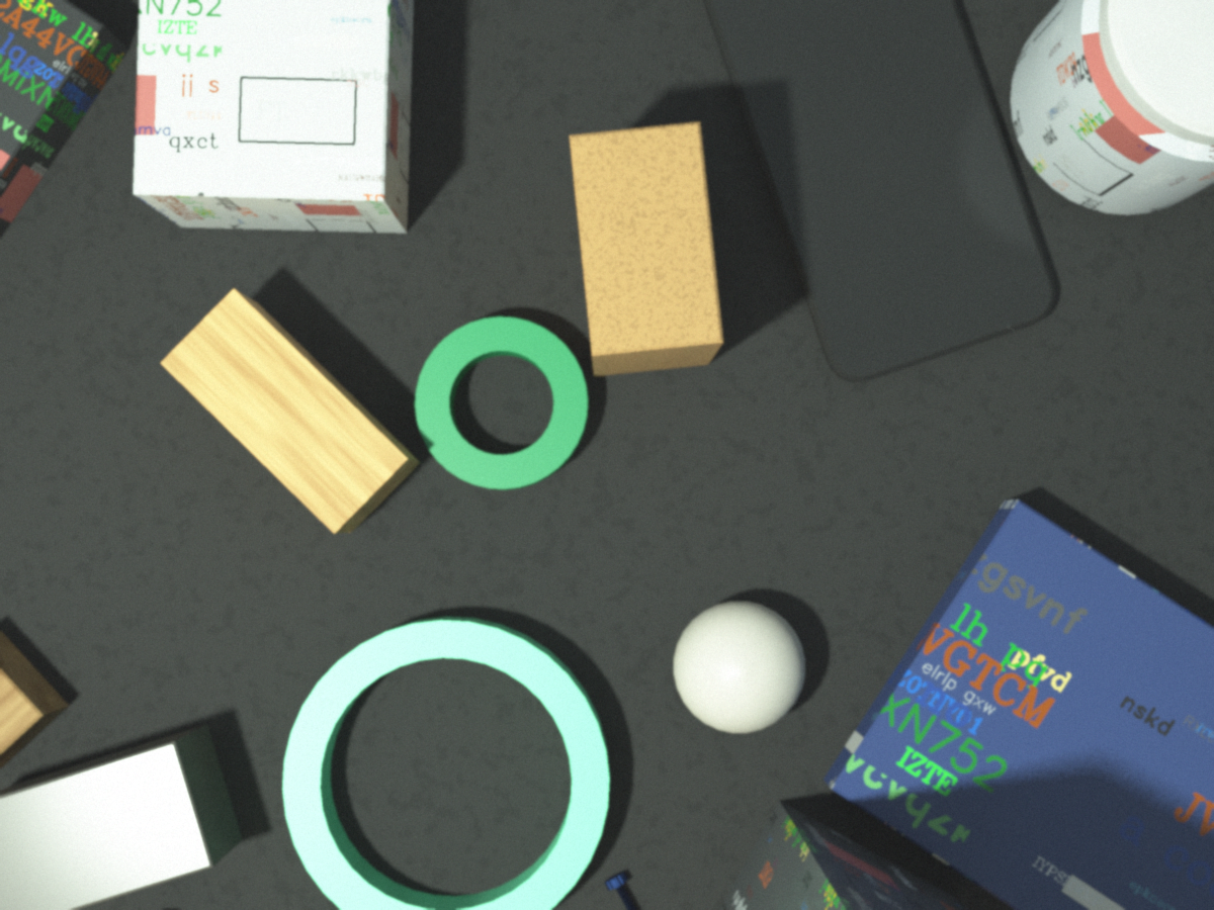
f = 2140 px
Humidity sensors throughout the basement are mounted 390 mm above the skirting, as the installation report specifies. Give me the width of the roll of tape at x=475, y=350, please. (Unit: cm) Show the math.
Distance from the camera ≈ 65.2 cm
Endpoints: (416, 403), (587, 403)
Size in the image = 587 - 416 = 171 px
Real size = distance from the camera × size in the image / focal length = 65.2 × 171 / 2140 = 5.2 cm
